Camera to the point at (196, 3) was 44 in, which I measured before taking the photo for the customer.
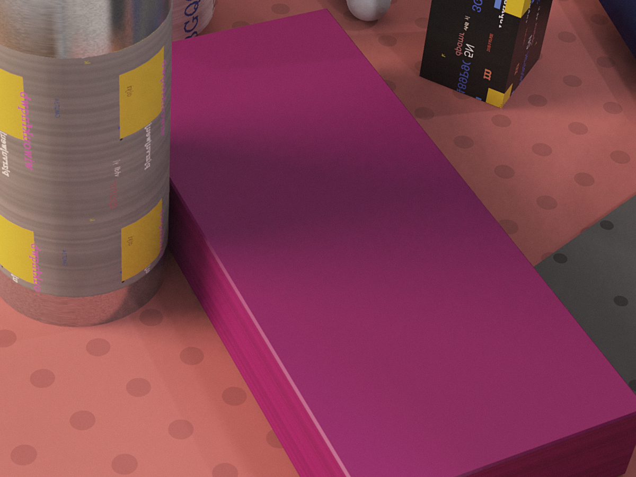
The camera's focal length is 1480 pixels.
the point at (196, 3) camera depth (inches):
44
